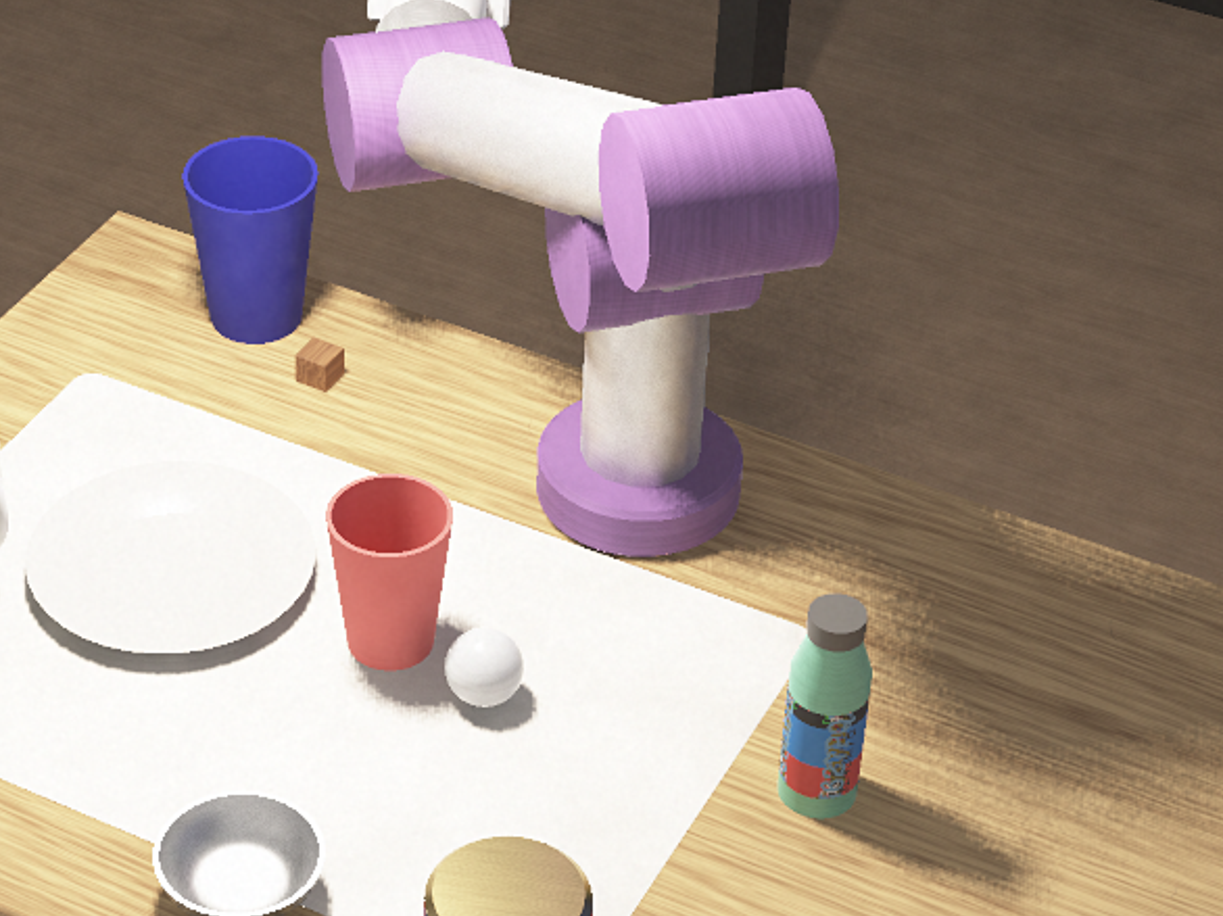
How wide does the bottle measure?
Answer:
0.04 metres
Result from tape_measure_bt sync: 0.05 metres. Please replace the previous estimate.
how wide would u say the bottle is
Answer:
0.05 metres
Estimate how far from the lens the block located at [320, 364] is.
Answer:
2.35 metres
